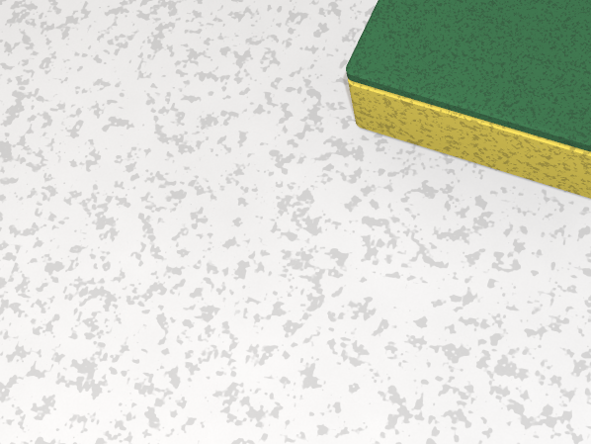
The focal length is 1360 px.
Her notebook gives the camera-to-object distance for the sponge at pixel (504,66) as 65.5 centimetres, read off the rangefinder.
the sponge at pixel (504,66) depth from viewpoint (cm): 65.5
